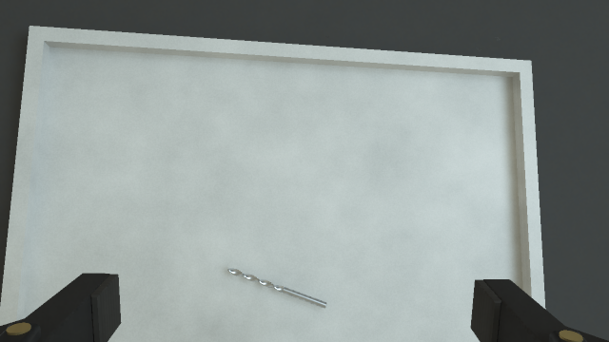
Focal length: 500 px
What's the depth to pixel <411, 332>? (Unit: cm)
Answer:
27.4cm
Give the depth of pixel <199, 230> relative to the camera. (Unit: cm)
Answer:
26.6cm
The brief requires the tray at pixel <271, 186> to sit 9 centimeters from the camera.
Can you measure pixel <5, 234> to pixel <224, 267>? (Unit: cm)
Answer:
11.2cm
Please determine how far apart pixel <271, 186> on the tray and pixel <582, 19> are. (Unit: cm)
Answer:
22.8cm
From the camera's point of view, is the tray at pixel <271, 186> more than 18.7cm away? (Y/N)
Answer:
Y
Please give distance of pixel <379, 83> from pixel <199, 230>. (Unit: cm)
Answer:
13.2cm
